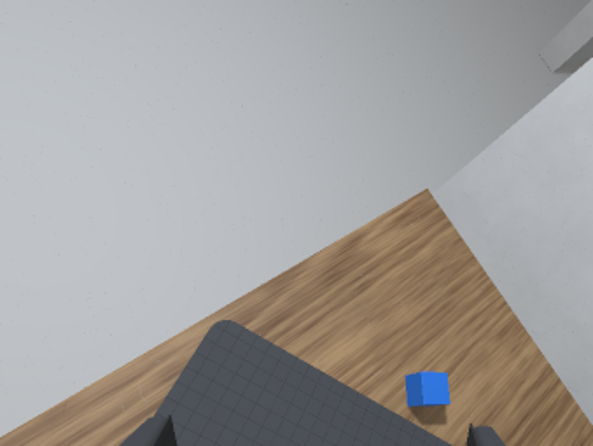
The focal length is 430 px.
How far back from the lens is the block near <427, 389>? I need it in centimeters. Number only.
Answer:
35
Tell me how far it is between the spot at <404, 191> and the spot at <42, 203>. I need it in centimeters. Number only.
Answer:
107.7
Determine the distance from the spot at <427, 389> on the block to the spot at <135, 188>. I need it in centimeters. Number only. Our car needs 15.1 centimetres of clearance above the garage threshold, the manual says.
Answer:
108.3
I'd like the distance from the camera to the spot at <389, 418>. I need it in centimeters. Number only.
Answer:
35.4
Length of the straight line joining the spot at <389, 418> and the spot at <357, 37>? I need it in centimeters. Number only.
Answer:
171.8
